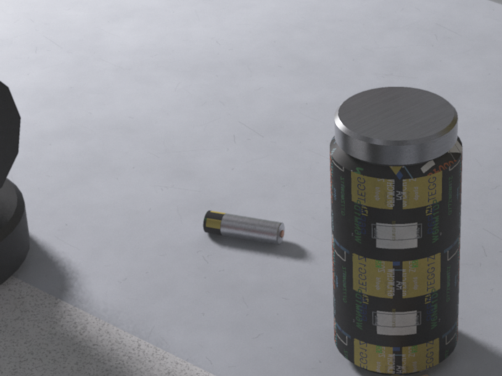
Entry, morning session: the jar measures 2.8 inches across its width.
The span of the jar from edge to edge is 2.8 inches.
